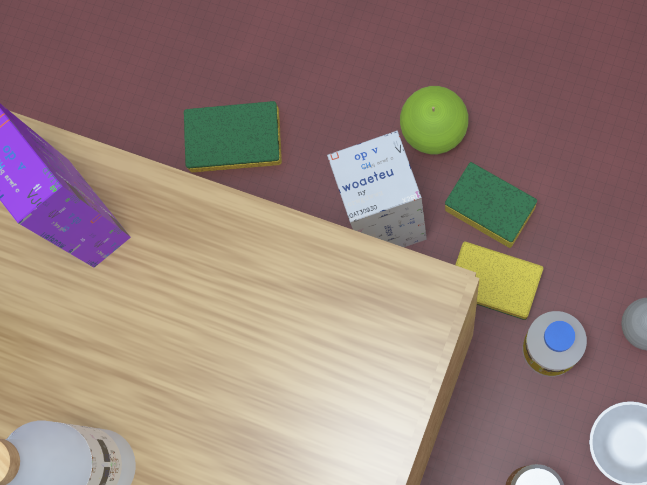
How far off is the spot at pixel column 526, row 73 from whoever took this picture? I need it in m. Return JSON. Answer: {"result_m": 1.35}
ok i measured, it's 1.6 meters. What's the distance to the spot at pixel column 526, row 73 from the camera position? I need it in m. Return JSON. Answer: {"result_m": 1.6}
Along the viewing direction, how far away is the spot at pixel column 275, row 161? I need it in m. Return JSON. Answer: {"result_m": 1.594}
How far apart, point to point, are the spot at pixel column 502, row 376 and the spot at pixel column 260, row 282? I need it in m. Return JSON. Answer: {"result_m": 0.51}
